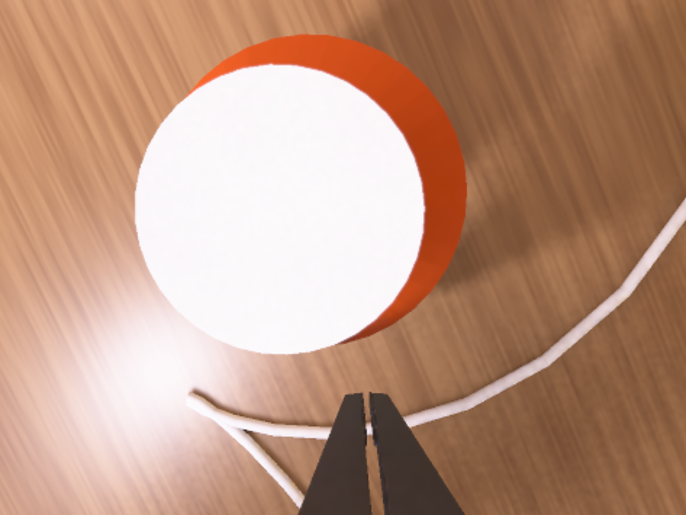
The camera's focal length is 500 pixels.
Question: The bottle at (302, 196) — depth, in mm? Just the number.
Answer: 51

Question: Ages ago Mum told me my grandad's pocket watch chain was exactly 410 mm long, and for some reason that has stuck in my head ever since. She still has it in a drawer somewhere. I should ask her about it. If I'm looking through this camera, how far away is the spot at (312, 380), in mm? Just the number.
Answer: 194

